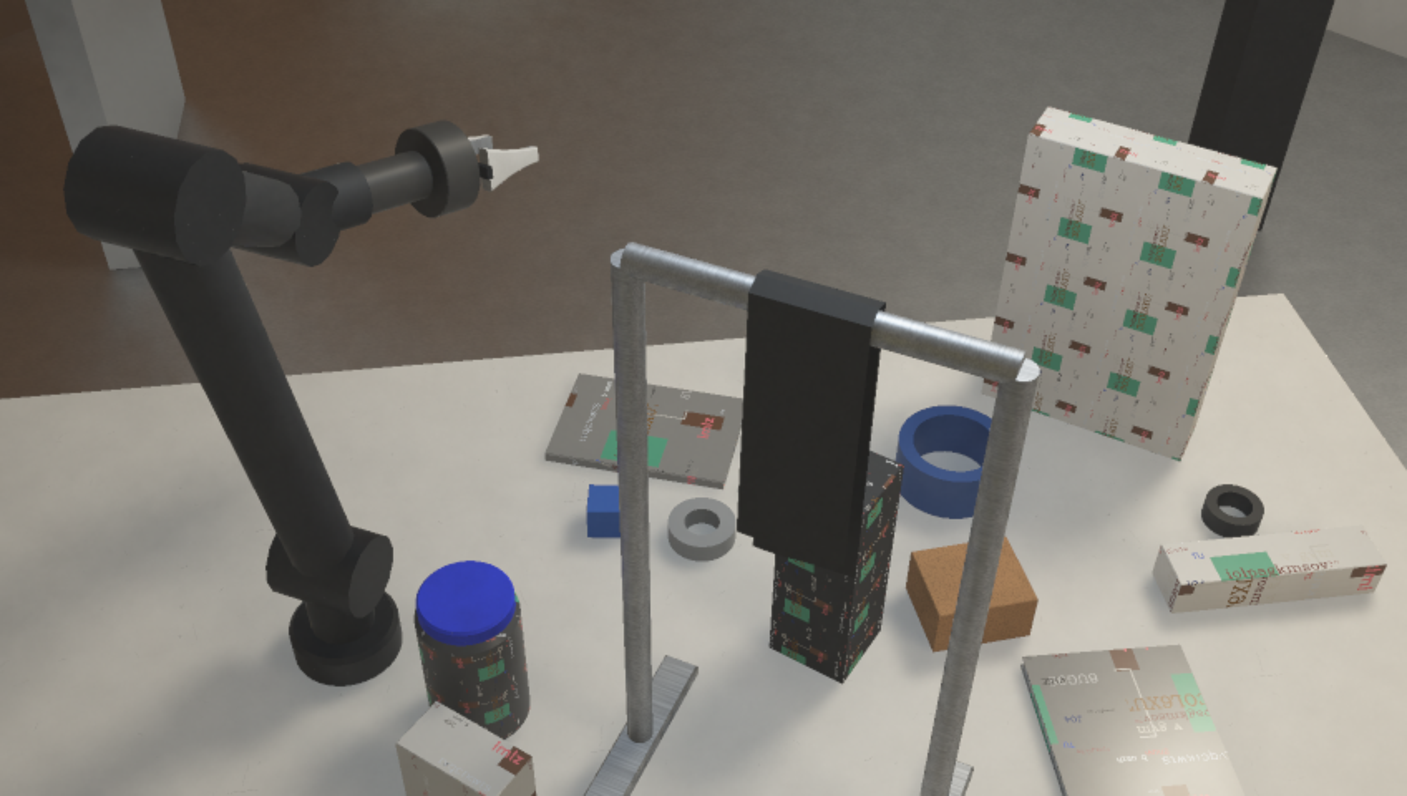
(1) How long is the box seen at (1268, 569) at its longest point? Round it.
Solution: My estimate is 0.2 meters.
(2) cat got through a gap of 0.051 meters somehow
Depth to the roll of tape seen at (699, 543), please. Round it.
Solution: 1.3 meters, roughly.
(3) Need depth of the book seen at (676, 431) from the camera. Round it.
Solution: Close to 1.4 meters.
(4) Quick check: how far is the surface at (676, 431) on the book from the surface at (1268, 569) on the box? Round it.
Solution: They're about 0.5 meters apart.
